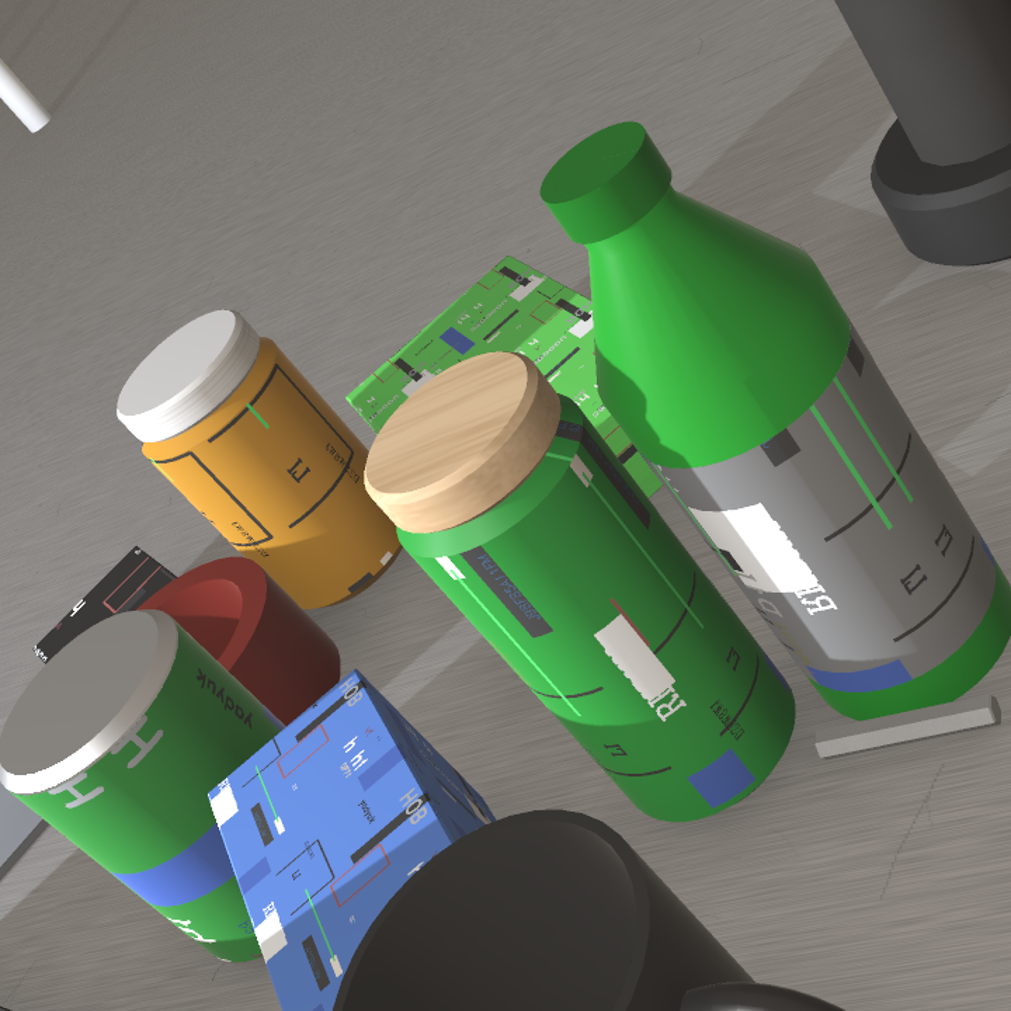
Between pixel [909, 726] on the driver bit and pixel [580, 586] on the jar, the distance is 106 millimeters.
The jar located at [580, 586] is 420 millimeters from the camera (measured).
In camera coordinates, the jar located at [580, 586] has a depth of 420 millimeters.
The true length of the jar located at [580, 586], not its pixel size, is 151 millimeters.
